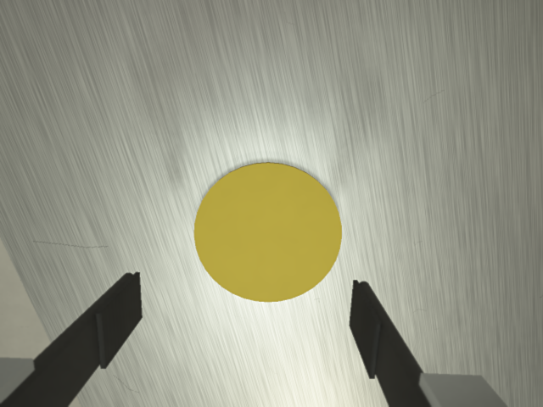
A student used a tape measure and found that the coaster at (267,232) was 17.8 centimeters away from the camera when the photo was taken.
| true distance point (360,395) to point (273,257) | 11.4 centimeters |
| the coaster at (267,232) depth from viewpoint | 17.8 centimeters |
